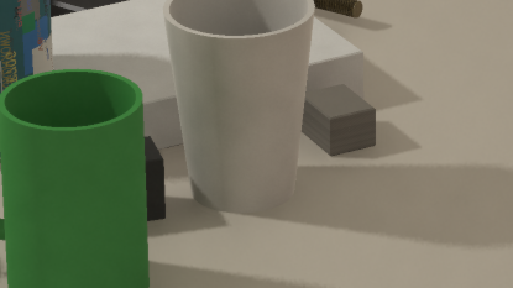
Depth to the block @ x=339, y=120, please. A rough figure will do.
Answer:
156 centimetres
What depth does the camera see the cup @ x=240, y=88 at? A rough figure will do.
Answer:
147 centimetres
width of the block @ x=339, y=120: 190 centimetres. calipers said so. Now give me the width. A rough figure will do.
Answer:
190 centimetres can't be right. It looks like about 4 centimetres.
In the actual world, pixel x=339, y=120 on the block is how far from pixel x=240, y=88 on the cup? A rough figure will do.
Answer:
10 centimetres
